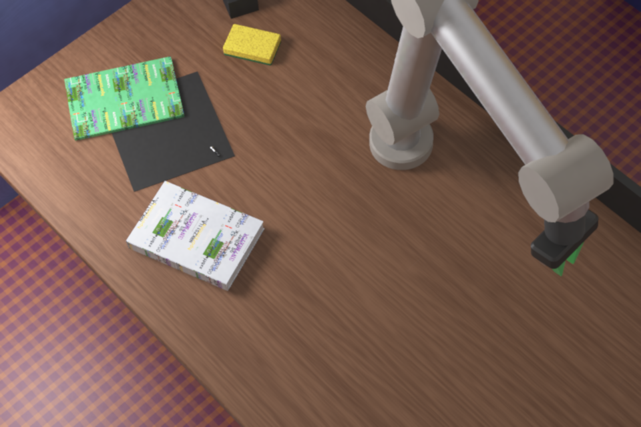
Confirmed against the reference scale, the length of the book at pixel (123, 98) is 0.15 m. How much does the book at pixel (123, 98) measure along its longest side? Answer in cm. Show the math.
Physical size ≈ 15.0 cm (your figure)
Answer: 15.0 cm
